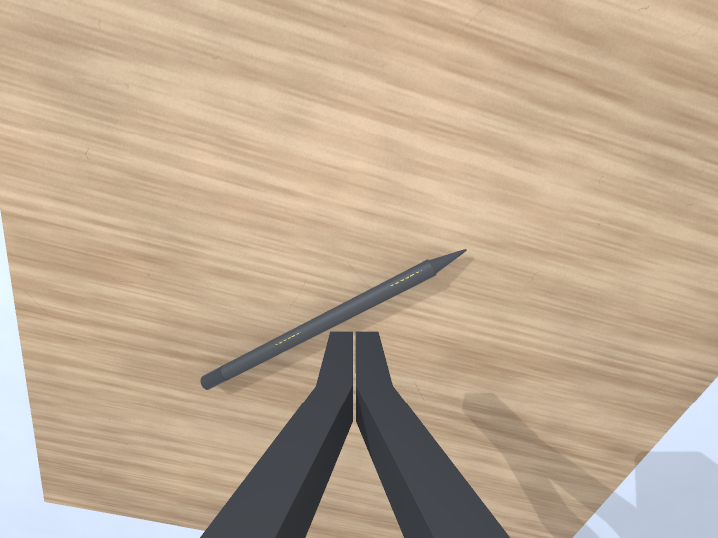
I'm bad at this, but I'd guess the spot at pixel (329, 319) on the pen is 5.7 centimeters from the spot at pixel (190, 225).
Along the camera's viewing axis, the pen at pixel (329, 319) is 15.6 centimeters out.
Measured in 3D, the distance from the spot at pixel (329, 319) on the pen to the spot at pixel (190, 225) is 7.5 centimeters.
